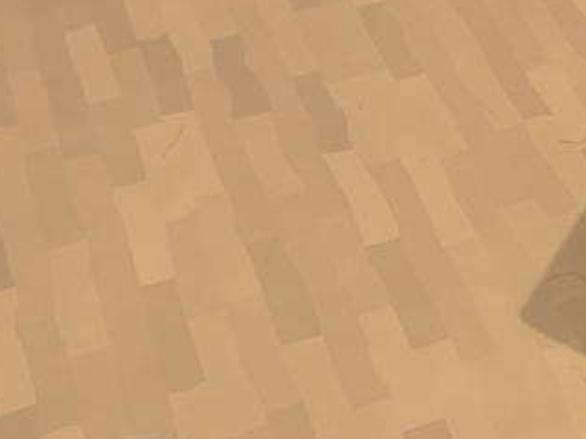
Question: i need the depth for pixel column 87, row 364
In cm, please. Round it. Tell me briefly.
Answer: 25 centimeters from the camera.

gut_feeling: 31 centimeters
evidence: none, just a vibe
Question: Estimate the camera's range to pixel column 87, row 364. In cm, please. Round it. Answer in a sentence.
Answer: The camera is 25 centimeters from pixel column 87, row 364.

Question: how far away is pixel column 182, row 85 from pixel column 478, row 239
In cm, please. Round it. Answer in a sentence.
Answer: I get 11 centimeters.

